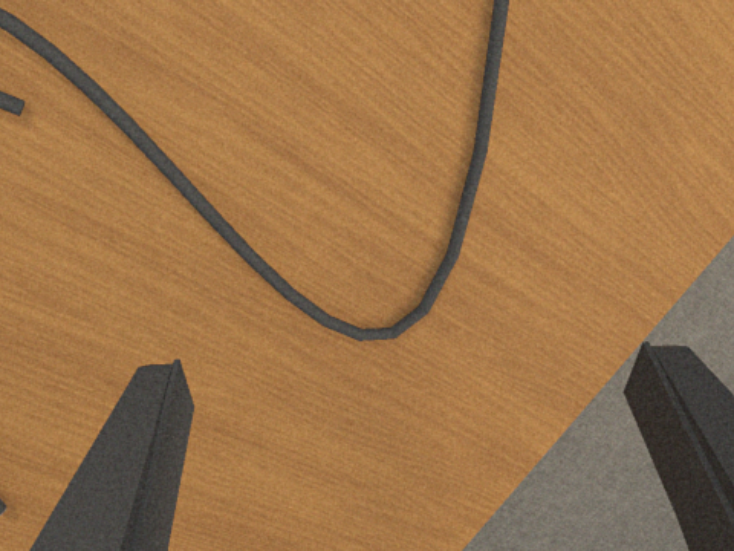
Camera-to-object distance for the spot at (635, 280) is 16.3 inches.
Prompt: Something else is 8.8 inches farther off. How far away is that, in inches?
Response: 25.1 inches

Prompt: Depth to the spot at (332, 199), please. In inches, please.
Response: 13 inches

